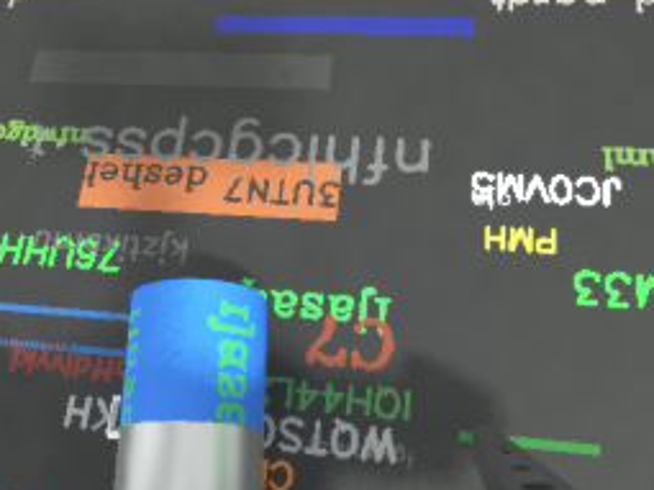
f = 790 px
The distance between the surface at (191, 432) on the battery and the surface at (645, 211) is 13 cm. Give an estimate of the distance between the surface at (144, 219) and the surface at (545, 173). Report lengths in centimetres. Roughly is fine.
11 cm.
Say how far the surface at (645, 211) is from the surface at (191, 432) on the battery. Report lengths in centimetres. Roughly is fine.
13 cm.
